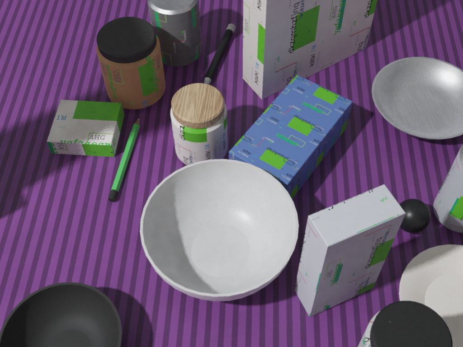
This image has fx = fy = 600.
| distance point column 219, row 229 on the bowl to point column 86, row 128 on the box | 9 in. |
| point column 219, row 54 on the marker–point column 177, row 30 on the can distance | 4 in. |
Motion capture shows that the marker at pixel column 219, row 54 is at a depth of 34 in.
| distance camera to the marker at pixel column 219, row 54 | 34 in. |
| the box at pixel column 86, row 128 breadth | 3 in. |
